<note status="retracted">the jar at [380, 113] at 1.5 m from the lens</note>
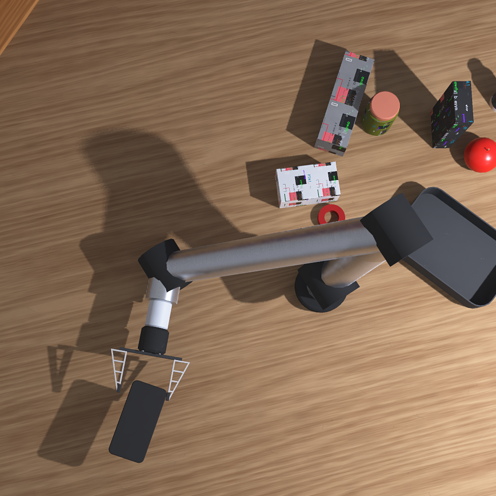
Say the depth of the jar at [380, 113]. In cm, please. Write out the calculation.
Physical size ~ 6.7 cm
Opposite edges: (366, 106), (394, 120)
Size in pixels = sqrt((394 - 366)**2 + (120 - 106)**2) = 31 px
Focal length ~ 760 px
Distance = focal length * physical size / size in pixels = 760 * 6.7 / 31 = 164.3 cm
